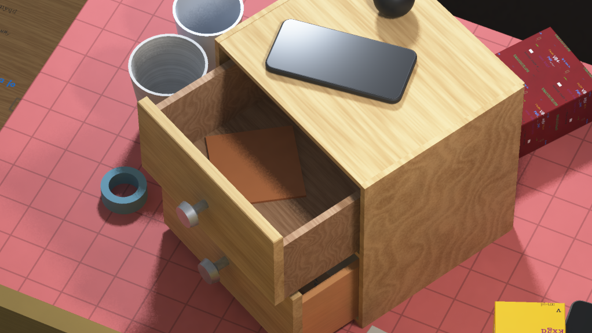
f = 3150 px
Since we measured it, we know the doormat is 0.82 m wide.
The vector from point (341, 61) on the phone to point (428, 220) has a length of 0.19 m.
